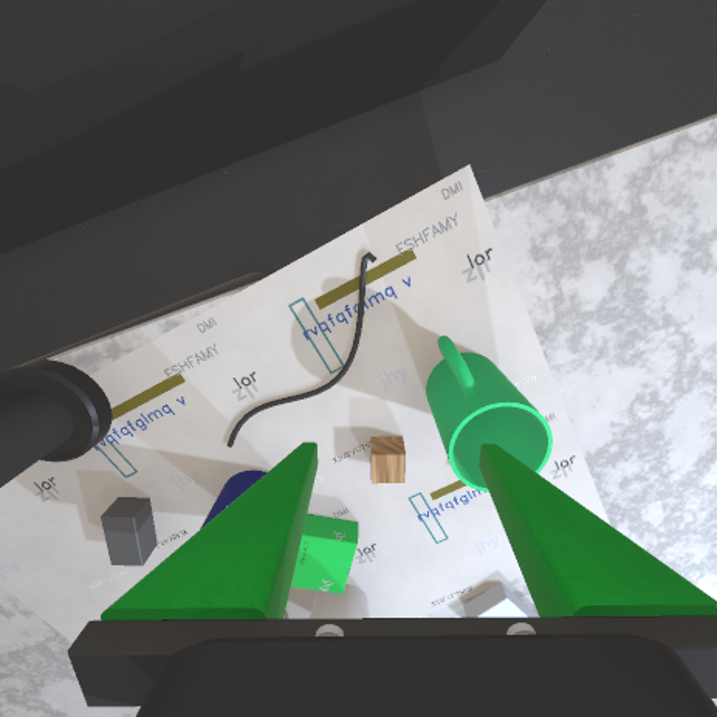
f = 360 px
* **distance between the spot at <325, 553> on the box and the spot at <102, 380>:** 257 mm
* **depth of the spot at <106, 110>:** 454 mm
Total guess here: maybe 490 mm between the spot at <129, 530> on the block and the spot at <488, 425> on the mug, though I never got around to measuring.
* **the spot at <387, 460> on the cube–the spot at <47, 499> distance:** 336 mm
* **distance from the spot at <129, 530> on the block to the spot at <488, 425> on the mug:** 343 mm
